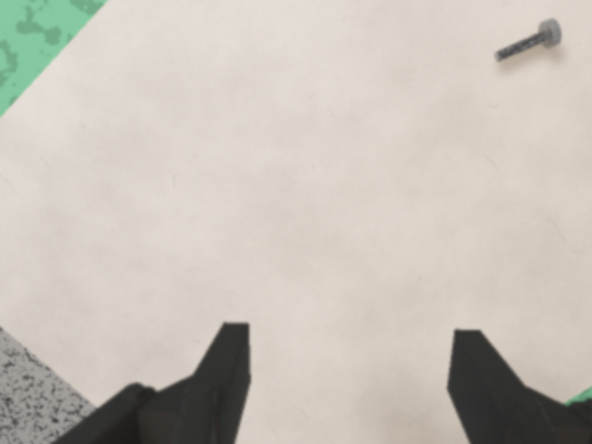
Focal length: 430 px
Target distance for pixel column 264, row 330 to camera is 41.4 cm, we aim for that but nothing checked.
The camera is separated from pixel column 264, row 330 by 24.3 cm.
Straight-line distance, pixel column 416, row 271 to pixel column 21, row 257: 21.3 cm.
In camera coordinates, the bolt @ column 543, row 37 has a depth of 18.5 cm.
